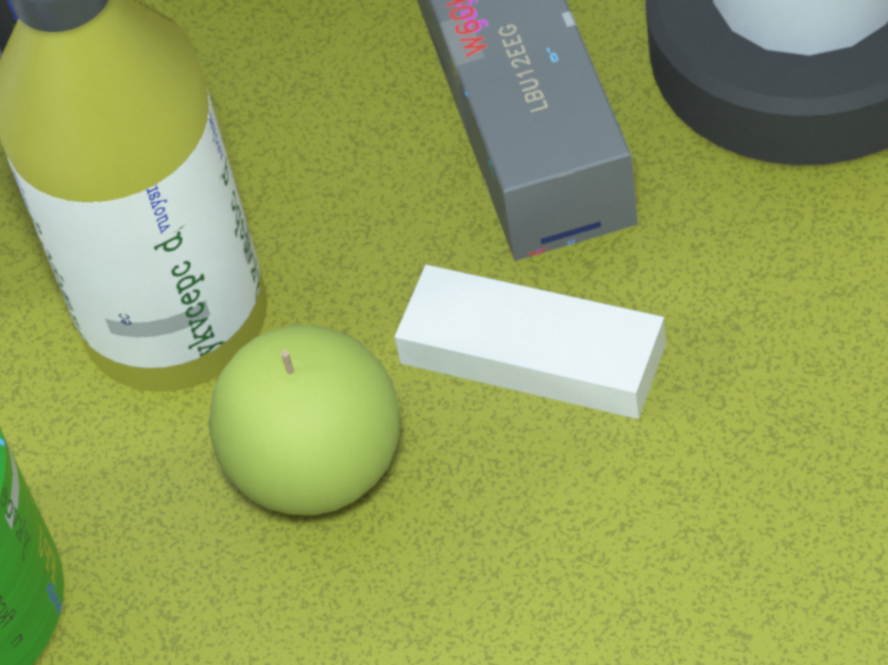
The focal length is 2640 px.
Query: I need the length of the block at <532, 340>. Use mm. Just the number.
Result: 85
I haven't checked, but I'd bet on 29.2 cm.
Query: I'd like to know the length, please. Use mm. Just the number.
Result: 85
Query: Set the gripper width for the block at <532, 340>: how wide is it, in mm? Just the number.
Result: 34
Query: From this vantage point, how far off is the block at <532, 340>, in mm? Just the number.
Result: 864
